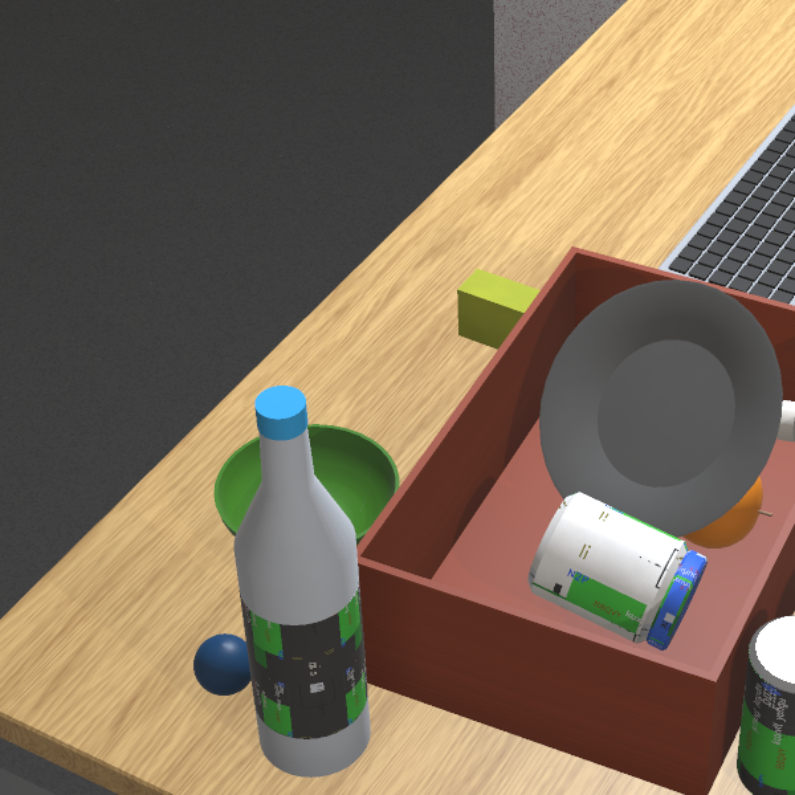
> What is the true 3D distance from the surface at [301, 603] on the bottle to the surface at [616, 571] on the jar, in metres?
0.25
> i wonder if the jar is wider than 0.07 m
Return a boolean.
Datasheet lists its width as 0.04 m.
false
